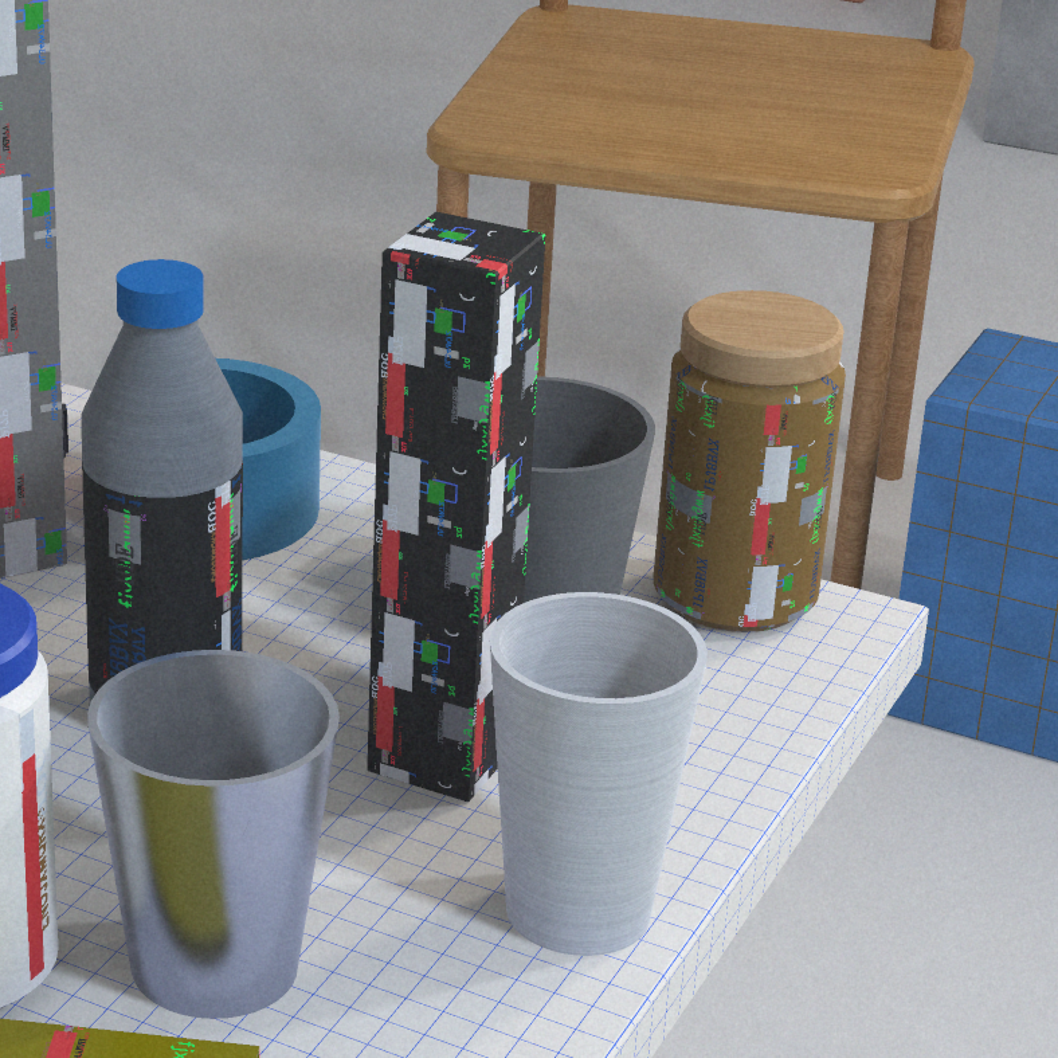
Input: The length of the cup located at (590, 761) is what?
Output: 11.7 cm
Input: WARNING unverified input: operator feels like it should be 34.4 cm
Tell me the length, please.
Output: 11.7 cm
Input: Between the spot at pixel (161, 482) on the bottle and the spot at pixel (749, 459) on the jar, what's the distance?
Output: 23.6 cm
